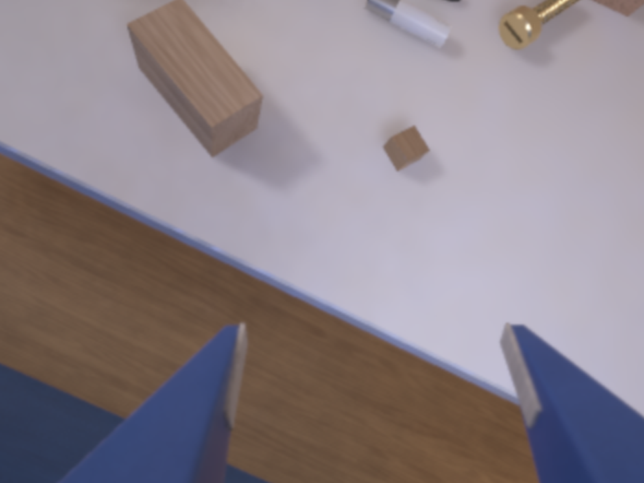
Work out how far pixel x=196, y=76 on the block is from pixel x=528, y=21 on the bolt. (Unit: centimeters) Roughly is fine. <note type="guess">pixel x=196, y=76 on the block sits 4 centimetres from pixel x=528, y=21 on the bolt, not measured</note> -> 25
